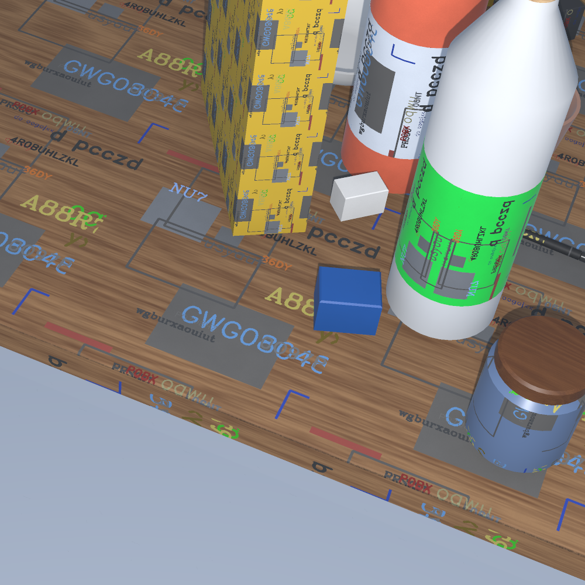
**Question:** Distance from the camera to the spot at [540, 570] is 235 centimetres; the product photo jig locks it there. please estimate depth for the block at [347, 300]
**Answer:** 129 centimetres

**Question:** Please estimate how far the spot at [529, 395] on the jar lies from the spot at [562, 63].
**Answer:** 28 centimetres

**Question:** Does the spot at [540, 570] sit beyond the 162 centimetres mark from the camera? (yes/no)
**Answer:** yes

